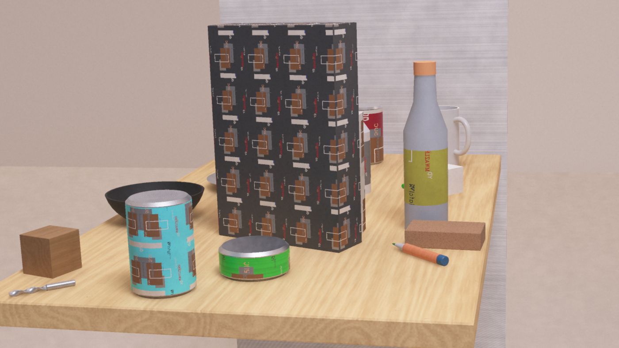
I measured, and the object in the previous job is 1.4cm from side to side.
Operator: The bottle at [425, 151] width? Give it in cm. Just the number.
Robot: 5.9
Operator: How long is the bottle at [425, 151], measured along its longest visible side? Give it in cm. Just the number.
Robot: 21.3
